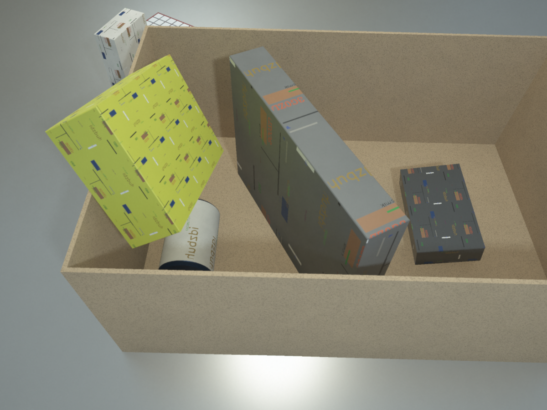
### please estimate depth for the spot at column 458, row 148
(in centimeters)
80.4 cm

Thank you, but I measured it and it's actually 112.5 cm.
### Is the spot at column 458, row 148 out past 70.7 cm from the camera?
Yes

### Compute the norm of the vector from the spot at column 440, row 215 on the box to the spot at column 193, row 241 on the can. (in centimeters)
50.9 cm

